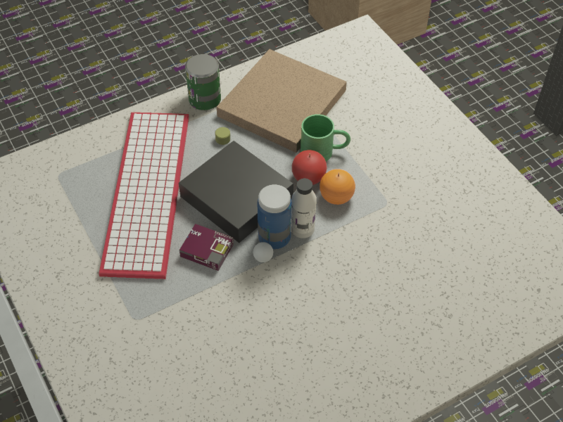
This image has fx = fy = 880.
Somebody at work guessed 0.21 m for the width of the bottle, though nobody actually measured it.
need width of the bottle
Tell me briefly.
Just about 0.05 m.
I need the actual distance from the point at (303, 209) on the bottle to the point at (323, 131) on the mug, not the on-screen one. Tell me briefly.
Estimated: 0.27 m.
